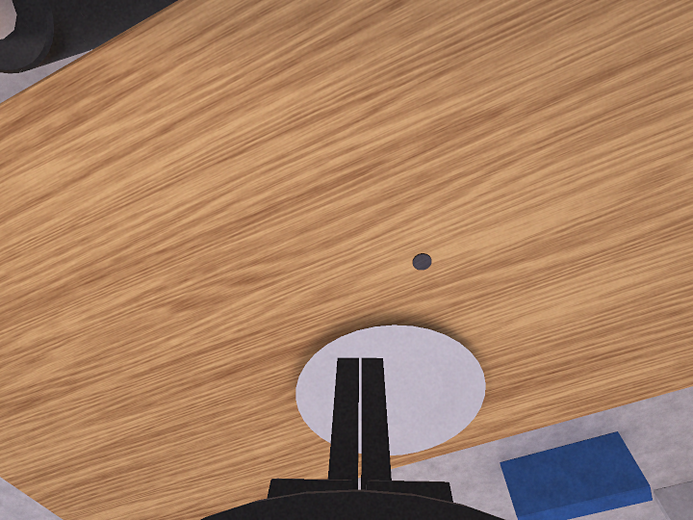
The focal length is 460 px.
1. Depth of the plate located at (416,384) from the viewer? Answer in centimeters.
Close to 54.6 cm.
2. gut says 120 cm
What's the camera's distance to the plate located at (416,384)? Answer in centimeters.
Its depth is about 54.6 cm.
